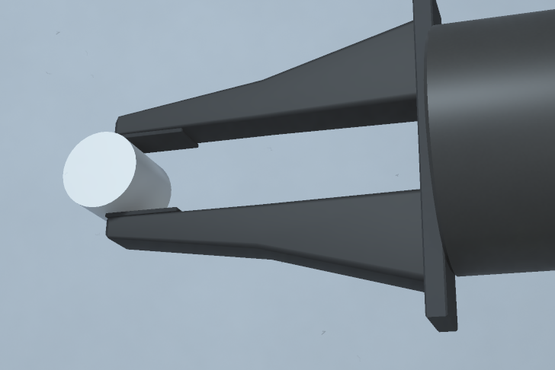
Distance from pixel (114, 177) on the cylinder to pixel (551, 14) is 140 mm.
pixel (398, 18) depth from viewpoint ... 628 mm
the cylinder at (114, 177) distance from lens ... 289 mm
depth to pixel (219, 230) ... 279 mm
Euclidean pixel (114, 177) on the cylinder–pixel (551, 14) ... 140 mm
